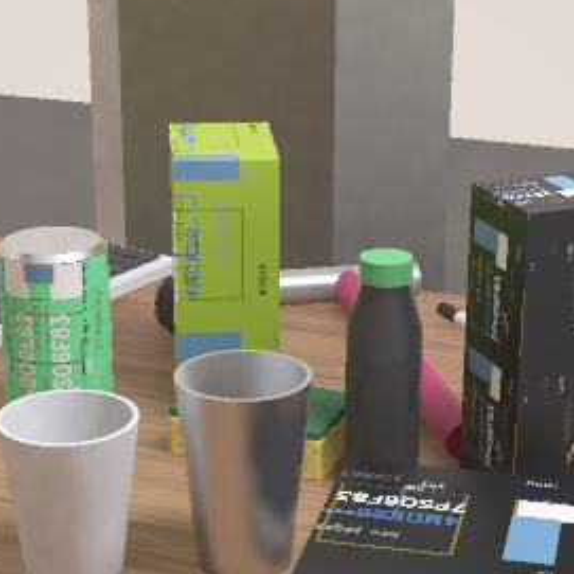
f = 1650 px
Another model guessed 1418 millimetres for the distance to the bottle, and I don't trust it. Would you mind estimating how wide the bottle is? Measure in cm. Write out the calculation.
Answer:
Distance ~ 92.3 cm
Edges: (345, 355), (419, 357)
Span in the image = sqrt((419 - 345)**2 + (357 - 355)**2) = 74 px
Actual span = distance * span in the image / focal length = 92.3 * 74 / 1650 = 4.1 cm
